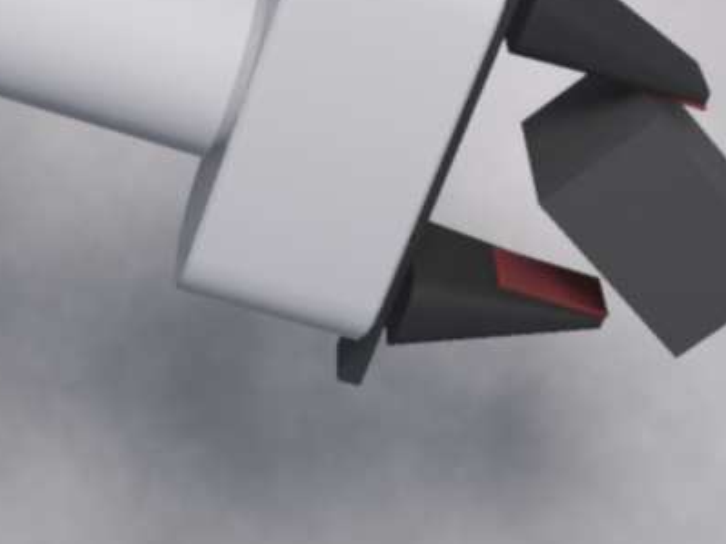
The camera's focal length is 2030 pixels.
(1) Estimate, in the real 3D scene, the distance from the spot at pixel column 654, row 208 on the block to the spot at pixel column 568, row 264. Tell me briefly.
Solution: Somewhere around 27.7 cm.
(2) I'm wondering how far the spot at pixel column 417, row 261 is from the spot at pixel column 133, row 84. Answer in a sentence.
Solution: I get 8 cm.
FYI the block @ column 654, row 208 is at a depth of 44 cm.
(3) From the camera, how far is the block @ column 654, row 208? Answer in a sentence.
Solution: That's 44 cm.
